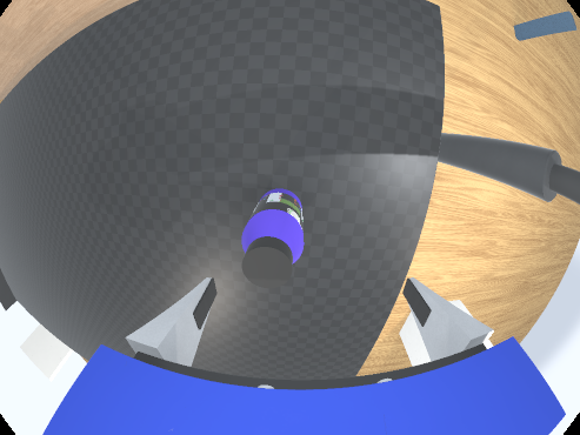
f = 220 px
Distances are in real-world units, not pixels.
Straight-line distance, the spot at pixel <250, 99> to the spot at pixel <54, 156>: 35cm.
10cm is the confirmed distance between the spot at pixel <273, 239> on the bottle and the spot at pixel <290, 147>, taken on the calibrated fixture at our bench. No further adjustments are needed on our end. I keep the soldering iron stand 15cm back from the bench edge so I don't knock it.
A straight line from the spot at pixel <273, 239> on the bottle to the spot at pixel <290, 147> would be 10cm long.
